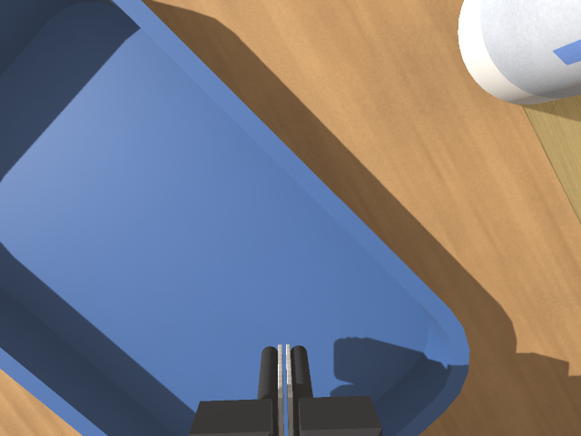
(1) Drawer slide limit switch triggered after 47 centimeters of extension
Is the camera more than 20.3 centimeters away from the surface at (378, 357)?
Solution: no
